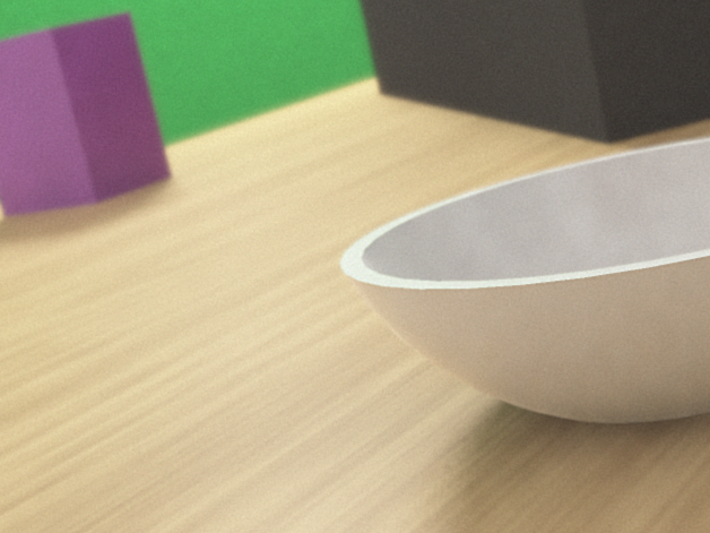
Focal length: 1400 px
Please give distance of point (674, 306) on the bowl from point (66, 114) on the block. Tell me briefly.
About 457 mm.
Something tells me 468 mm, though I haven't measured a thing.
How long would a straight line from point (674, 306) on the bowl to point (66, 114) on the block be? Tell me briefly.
About 457 mm, straight-line.
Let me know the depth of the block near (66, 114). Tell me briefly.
Around 581 mm.
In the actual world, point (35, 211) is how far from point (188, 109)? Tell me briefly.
My estimate is 2291 mm.
